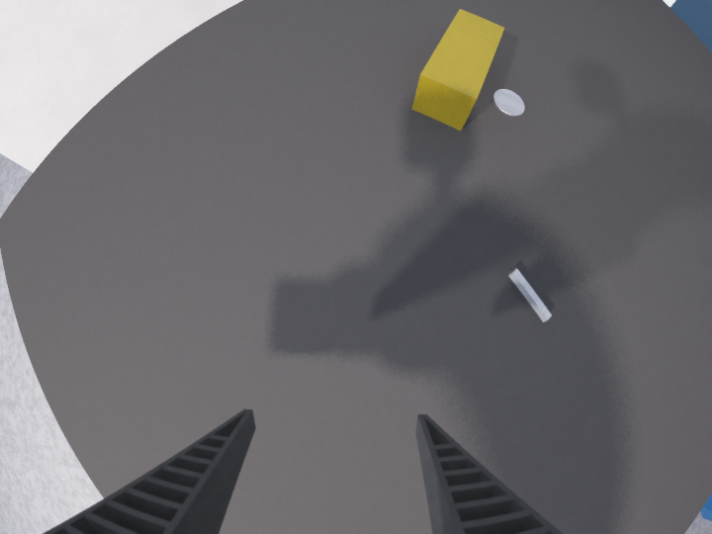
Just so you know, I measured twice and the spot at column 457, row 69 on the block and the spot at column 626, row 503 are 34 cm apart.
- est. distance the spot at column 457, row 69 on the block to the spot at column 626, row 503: 34 cm
